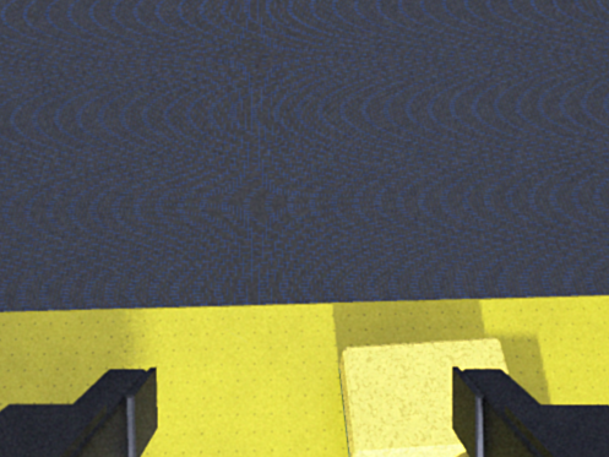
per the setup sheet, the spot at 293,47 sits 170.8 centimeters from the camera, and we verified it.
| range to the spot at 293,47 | 170.8 centimeters |
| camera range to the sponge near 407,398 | 31.1 centimeters |
